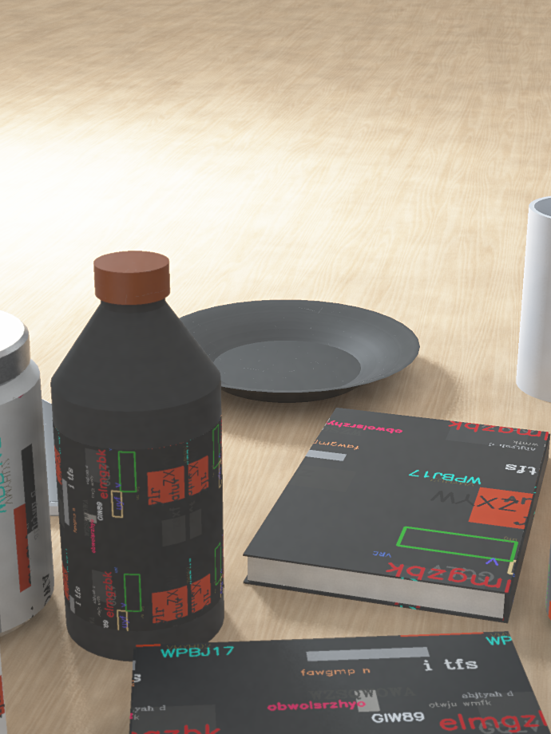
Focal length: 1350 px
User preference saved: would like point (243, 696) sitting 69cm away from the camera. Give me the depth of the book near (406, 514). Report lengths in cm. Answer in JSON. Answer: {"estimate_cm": 65.1}
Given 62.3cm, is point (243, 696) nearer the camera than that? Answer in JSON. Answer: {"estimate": true}
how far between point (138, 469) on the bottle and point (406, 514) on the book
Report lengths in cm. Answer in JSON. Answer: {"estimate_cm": 17.1}
